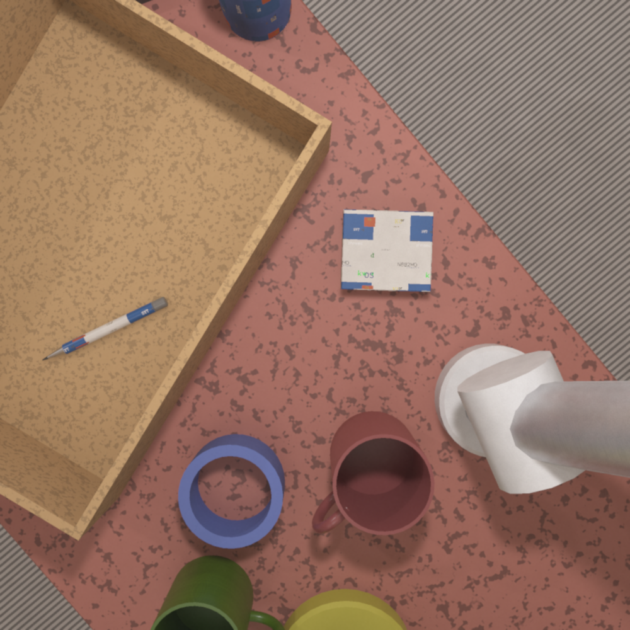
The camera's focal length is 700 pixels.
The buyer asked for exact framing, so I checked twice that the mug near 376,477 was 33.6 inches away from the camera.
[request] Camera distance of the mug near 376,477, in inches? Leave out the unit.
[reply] 33.6
